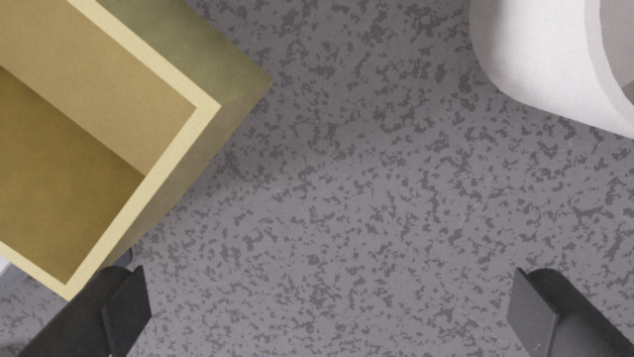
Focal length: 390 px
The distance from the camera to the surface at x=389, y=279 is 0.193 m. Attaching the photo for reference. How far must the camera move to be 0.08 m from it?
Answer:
0.113 m.
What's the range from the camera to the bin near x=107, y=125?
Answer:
0.174 m.
